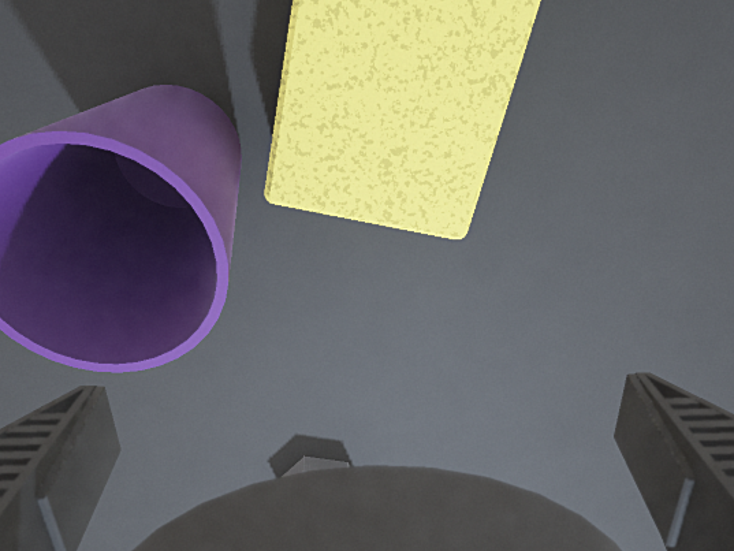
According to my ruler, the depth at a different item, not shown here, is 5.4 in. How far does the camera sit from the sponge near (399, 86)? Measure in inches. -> Approximately 8.2 in.
